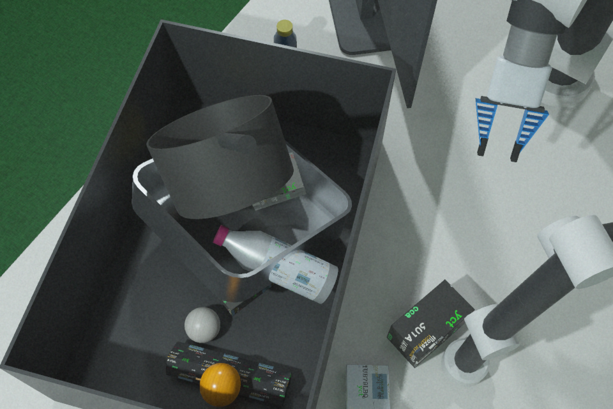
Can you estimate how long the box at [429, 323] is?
About 5.1 inches
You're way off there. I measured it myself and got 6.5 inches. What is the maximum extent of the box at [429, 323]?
6.5 inches
